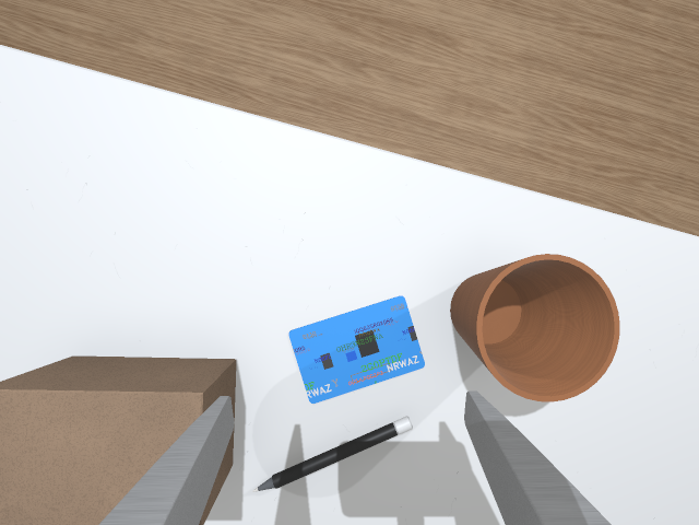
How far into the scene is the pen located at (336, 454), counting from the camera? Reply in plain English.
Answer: The camera sees the pen located at (336, 454) at a depth of 0.254 m.
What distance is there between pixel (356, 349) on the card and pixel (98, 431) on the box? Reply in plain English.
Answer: The 3D distance between pixel (356, 349) on the card and pixel (98, 431) on the box comes to 0.153 m.
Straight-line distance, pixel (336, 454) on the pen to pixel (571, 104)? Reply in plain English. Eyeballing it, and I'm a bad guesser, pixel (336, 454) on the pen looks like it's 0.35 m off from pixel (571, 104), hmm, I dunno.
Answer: Measured point to point, pixel (336, 454) on the pen and pixel (571, 104) are 1.04 m apart.
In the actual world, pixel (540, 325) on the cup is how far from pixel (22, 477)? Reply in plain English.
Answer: The direct distance between pixel (540, 325) on the cup and pixel (22, 477) works out to 0.302 m.
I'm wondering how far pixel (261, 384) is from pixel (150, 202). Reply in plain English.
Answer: Straight-line distance, pixel (150, 202) to pixel (261, 384): 0.147 m.
